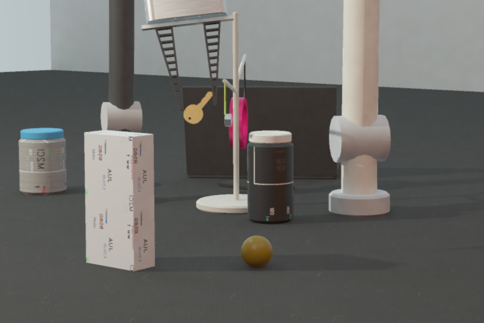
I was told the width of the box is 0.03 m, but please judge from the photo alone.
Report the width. roughly 0.1 m
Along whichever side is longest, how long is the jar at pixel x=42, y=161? roughly 0.12 m
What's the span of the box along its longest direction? roughly 0.18 m
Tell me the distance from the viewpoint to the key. roughly 1.69 m
